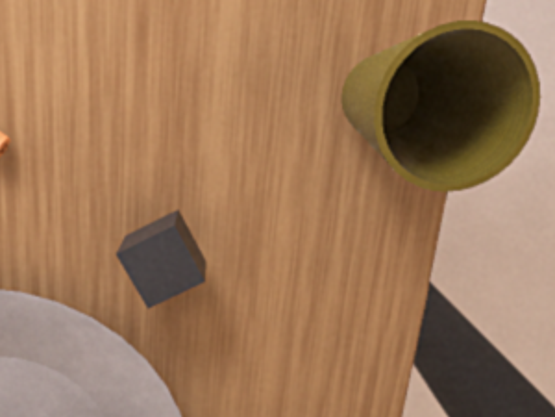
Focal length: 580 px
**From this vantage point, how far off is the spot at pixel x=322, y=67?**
That's 33.7 centimeters.

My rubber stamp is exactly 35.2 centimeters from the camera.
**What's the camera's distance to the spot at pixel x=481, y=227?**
Maybe 118.9 centimeters.

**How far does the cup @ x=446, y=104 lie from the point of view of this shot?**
About 31 centimeters from the camera.

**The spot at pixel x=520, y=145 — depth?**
Looks like 24.5 centimeters.

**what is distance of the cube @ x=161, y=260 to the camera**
Close to 31.5 centimeters.

